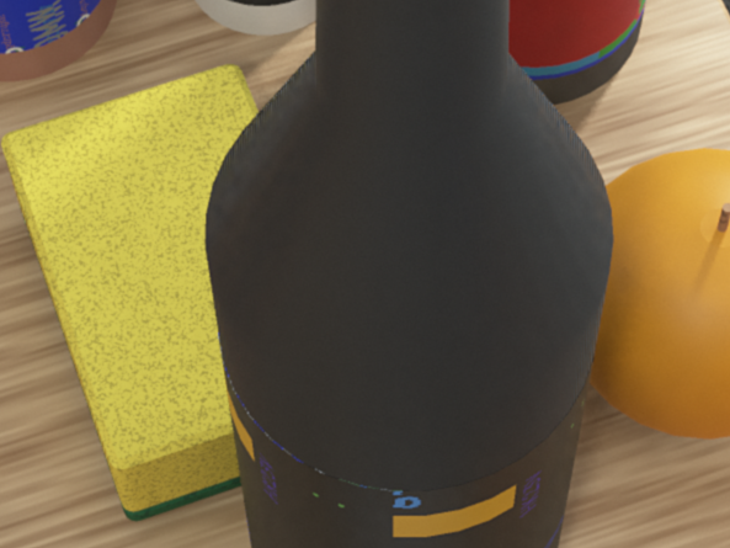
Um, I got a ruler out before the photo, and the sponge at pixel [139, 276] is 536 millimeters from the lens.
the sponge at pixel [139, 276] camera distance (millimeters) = 536
